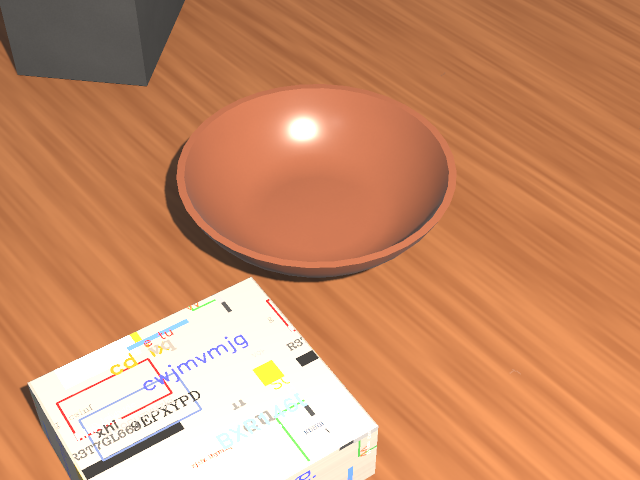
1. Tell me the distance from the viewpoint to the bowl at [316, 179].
16.9 in
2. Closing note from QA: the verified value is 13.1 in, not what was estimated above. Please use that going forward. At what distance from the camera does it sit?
13.1 in
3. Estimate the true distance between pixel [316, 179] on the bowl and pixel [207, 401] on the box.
4.3 in
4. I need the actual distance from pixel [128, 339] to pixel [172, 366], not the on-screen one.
0.6 in
